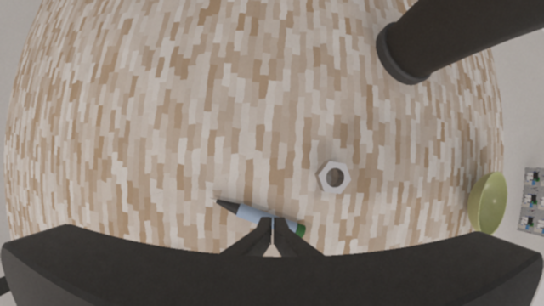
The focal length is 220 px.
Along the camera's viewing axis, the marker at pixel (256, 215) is 22.1 centimetres out.
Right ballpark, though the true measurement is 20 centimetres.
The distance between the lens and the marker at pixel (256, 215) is 20 centimetres.
